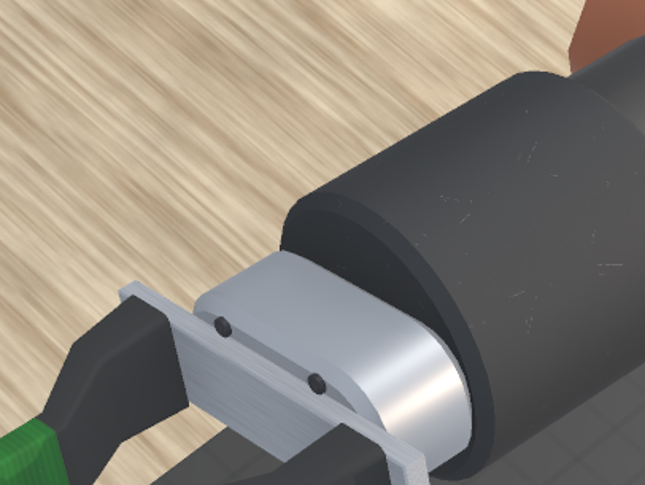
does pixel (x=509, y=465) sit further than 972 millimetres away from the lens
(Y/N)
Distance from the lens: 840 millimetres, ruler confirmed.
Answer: N
